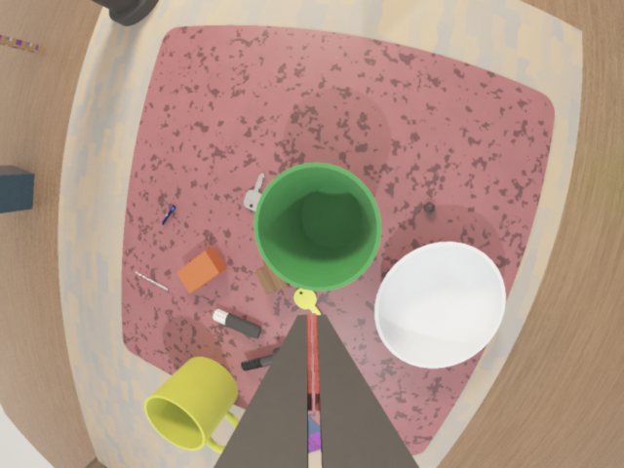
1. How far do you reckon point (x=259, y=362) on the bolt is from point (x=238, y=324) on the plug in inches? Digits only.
1.9
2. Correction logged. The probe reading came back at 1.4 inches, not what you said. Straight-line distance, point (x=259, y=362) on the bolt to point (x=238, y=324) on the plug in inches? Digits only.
1.4
